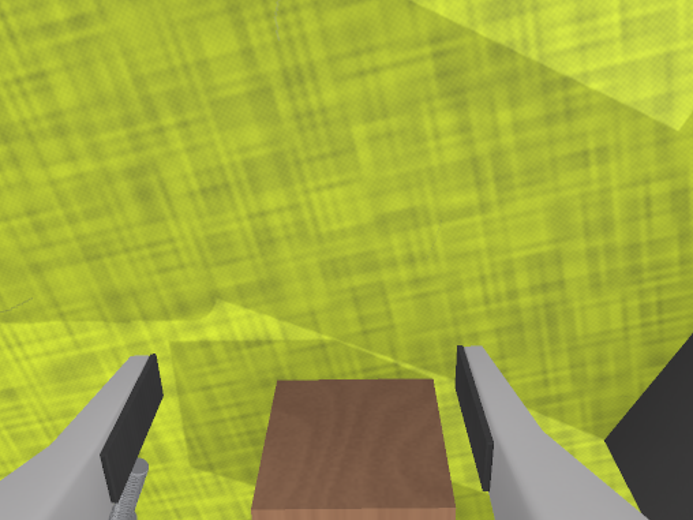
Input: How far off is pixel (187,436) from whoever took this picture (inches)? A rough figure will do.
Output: 7 inches
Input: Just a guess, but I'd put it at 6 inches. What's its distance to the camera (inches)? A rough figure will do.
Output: 7 inches
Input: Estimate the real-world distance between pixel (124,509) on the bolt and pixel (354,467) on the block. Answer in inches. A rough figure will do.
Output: 3 inches
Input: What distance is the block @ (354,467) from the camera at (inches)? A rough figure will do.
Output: 5 inches
